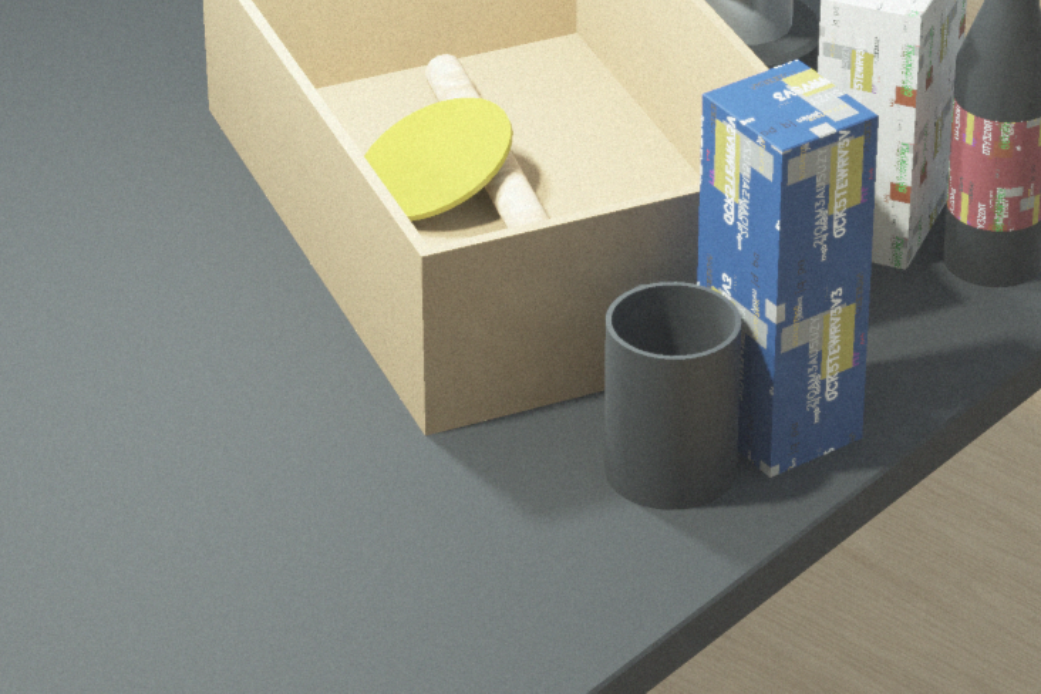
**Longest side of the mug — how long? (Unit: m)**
about 0.12m

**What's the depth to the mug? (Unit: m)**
about 1.93m

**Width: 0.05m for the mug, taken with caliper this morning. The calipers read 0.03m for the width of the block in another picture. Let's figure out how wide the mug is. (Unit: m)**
0.05m

